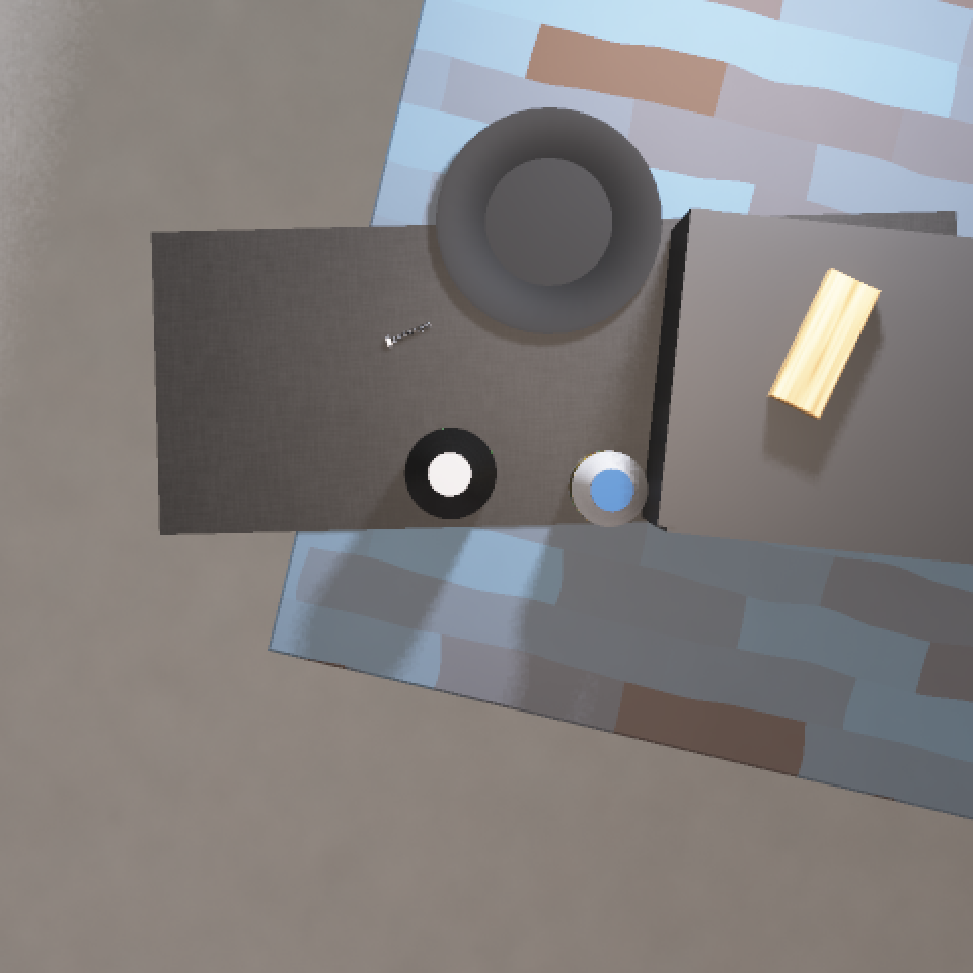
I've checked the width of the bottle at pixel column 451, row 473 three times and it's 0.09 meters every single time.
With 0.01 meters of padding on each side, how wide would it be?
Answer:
0.11 meters
